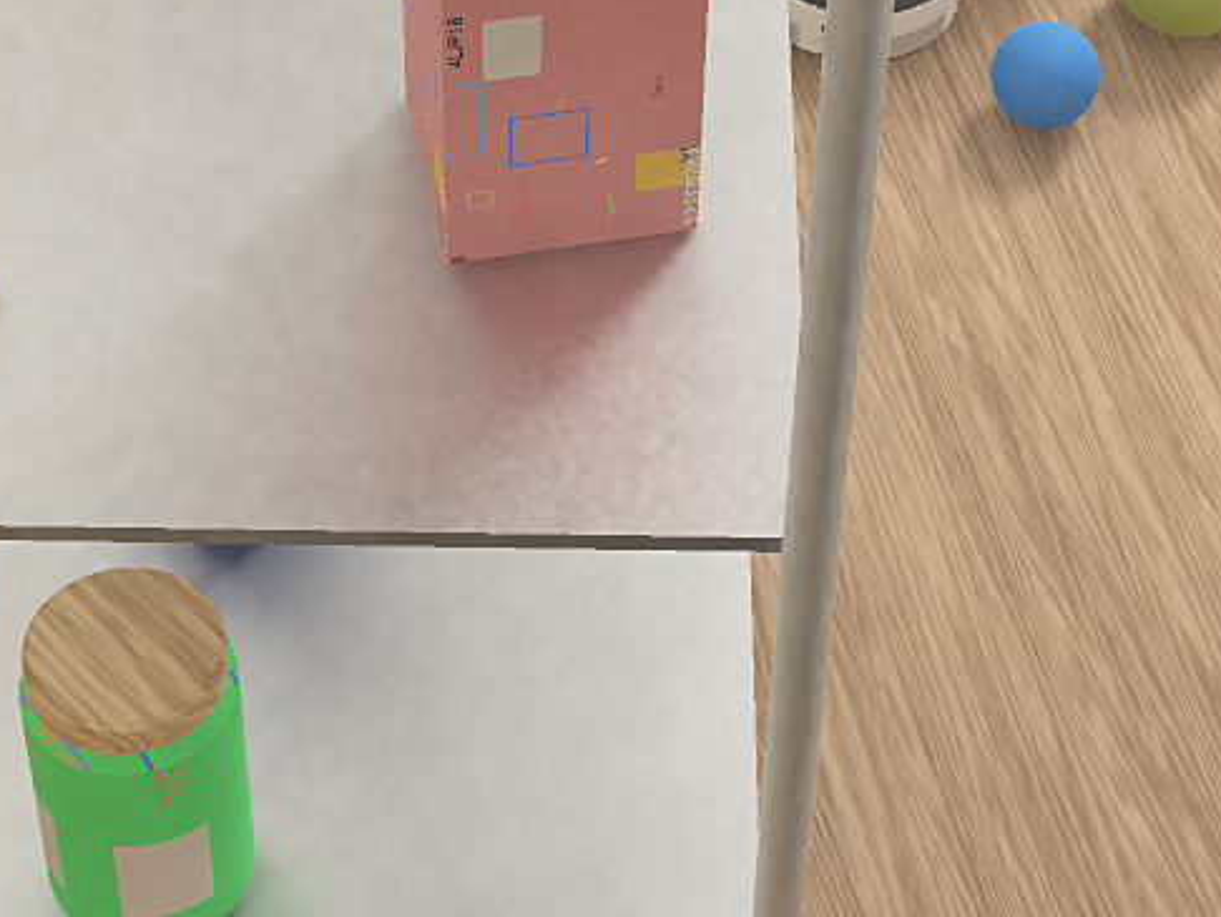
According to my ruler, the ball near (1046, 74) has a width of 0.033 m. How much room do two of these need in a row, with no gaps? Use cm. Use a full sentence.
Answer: That comes to 6.6 centimeters.
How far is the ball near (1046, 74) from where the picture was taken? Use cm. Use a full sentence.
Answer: Seen from the camera, the ball near (1046, 74) lies at a depth of 109.3 centimeters.
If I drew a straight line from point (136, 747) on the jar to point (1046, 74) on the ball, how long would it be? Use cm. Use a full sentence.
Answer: Measured in 3D, the distance from point (136, 747) on the jar to point (1046, 74) on the ball is 39 centimeters.
